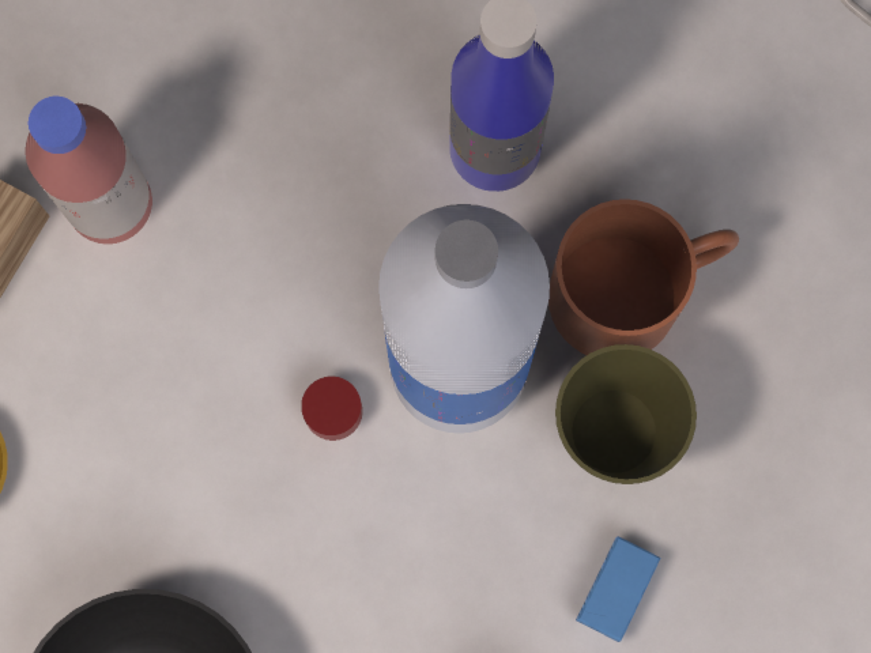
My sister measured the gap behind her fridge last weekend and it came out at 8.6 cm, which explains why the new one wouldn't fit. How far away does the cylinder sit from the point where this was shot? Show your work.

Real span ≈ 3.7 cm
Edges: (301, 408), (361, 408)
Span in pixels = 361 − 301 = 60 px
Focal length ≈ 1830 px
Depth = focal length × real span ÷ span in pixels = 1830 × 3.7 ÷ 60 = 112.8 cm
